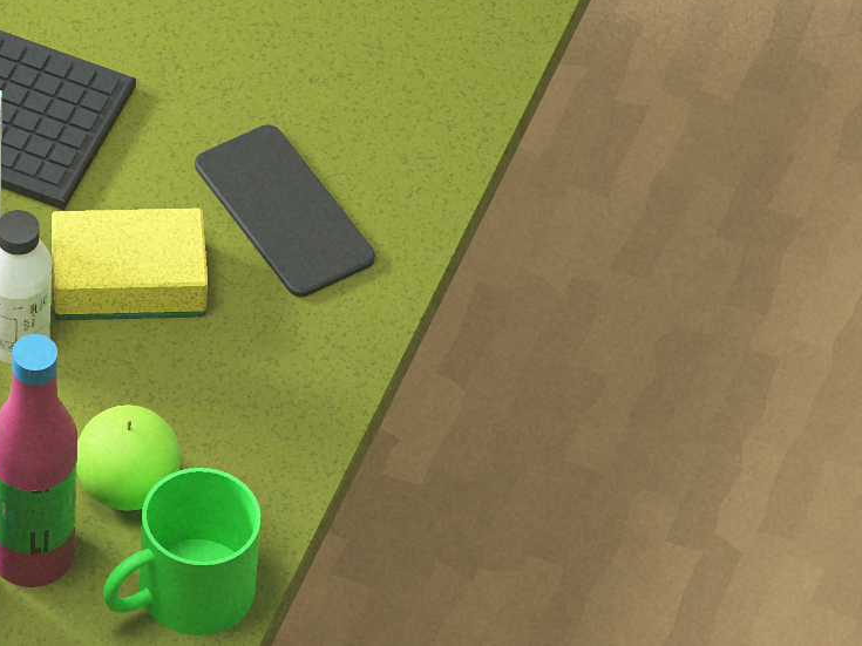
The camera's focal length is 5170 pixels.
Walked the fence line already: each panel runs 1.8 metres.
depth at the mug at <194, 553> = 3.6 metres.
